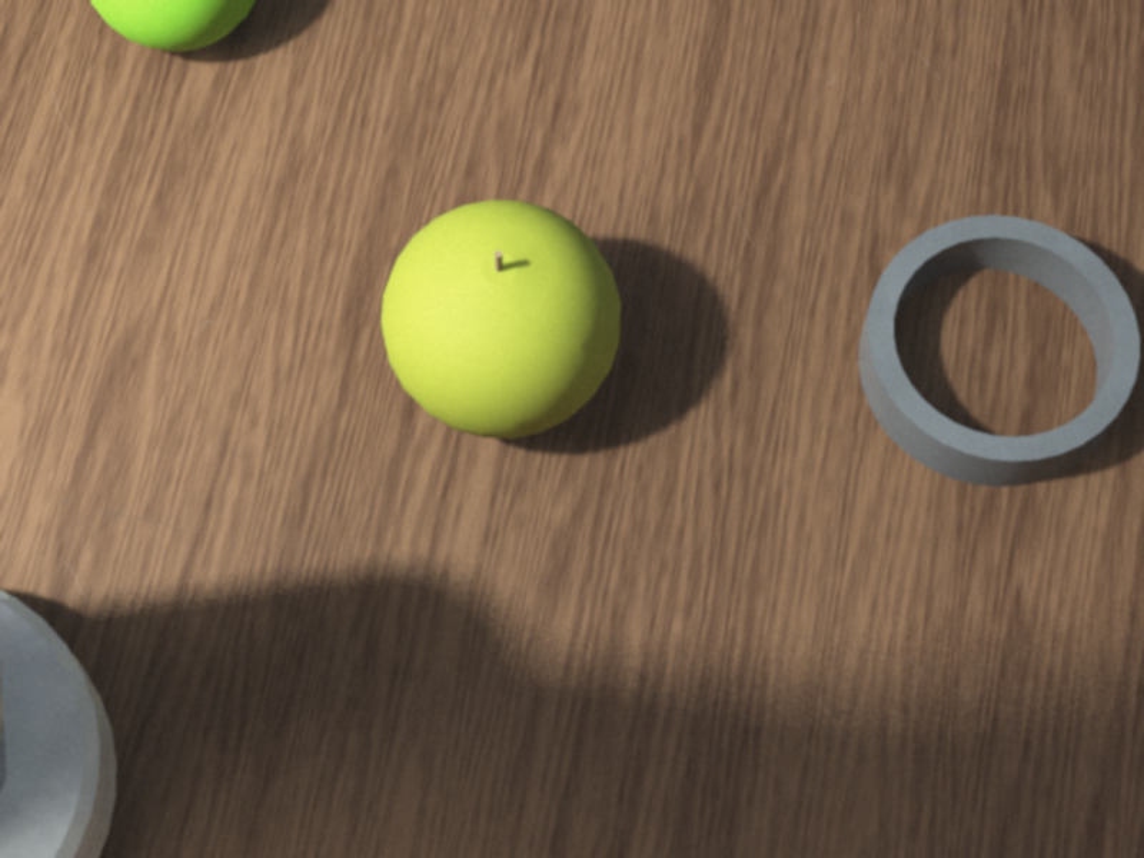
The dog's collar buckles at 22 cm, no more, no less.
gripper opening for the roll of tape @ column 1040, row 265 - 9 cm
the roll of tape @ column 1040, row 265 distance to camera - 74 cm
